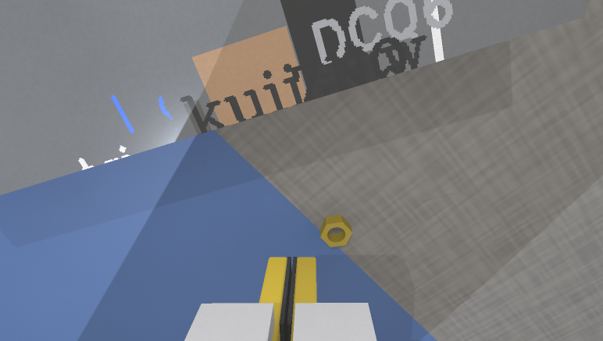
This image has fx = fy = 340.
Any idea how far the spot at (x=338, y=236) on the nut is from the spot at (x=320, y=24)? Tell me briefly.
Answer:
Around 7.4 centimetres.
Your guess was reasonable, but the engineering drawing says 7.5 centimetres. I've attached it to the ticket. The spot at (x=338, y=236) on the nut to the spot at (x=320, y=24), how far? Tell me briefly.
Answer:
Straight line: 7.5 centimetres.
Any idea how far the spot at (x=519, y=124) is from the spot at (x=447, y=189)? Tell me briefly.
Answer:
I get 3 centimetres.
